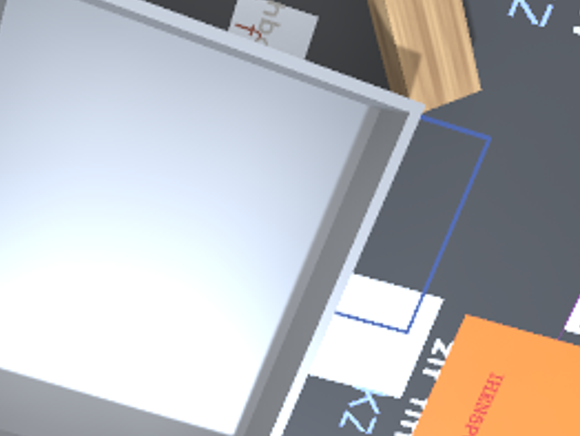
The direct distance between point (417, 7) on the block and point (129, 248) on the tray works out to 119 millimeters.
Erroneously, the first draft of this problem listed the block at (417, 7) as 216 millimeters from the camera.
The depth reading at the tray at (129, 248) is 236 millimeters.
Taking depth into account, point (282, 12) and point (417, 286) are 109 millimeters apart.
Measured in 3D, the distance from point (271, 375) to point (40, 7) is 151 millimeters.
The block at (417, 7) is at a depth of 232 millimeters.
